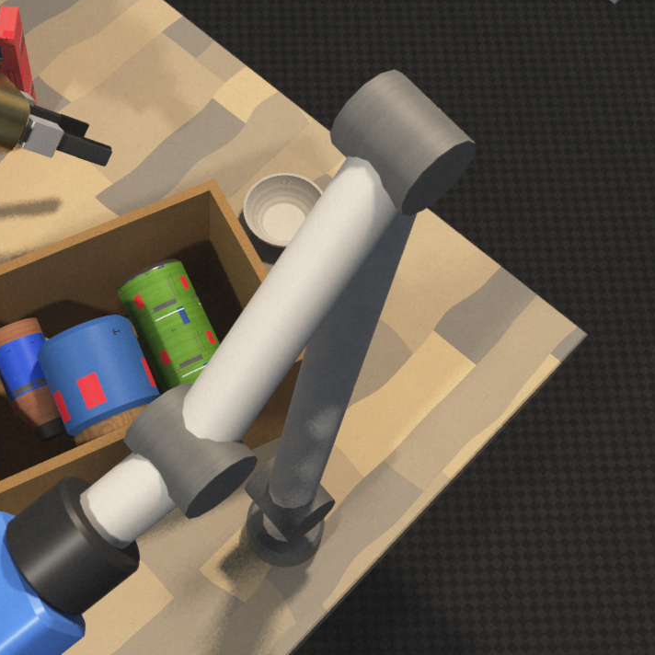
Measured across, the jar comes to 8.6cm.
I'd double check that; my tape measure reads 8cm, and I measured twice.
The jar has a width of 8cm.
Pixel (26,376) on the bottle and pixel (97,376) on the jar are 8.2cm apart.
